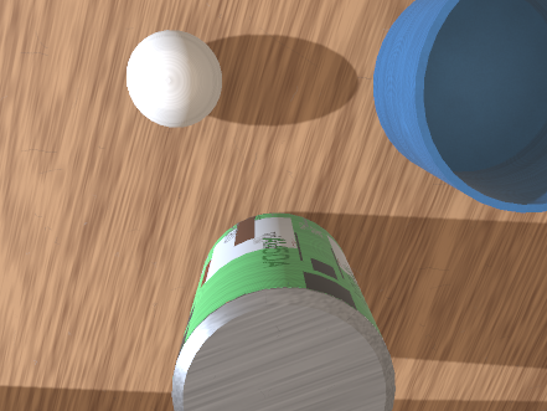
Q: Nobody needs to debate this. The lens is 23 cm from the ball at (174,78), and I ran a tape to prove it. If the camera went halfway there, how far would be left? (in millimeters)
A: 115
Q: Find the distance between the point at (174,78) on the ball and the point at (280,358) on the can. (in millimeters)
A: 116
